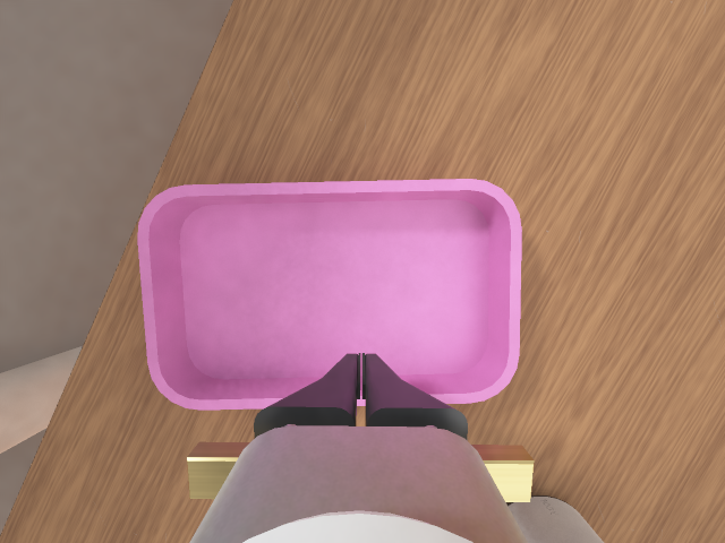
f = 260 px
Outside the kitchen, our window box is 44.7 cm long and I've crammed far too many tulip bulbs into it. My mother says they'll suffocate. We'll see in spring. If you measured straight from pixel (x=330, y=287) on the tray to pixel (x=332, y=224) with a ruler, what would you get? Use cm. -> Roughly 4.1 cm.
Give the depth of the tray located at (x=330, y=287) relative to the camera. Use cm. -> Roughly 17.1 cm.
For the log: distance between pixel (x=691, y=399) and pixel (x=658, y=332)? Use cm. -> Roughly 5.5 cm.
